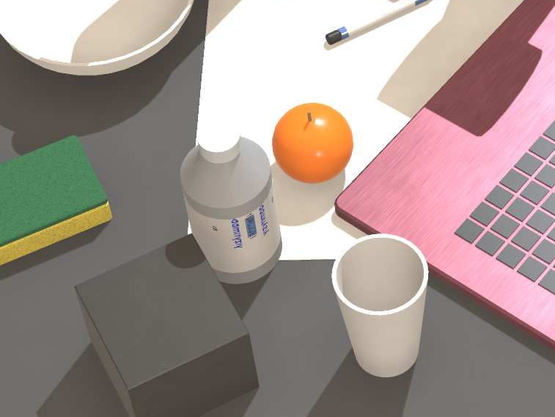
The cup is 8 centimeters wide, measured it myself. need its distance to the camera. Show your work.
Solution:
True size ≈ 8.0 cm (your figure)
Opposite edges: (343, 317), (425, 291)
Size in pixels = √((425 - 343)² + (317 - 291)²) = 86 px
Focal length ≈ 1970 px
Depth = focal length · true size / size in pixels = 1970 · 8.0 / 86 = 183.3 cm
